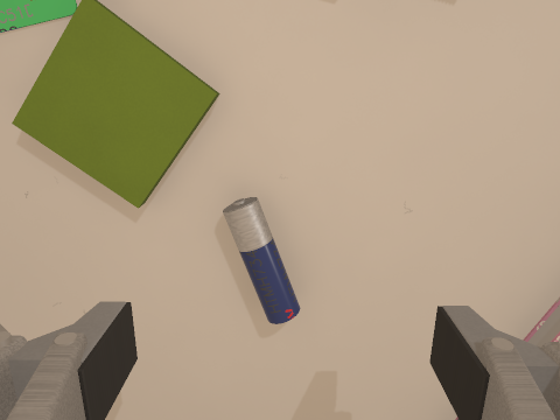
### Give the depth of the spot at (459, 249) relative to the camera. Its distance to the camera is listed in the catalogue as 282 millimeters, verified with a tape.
282 millimeters

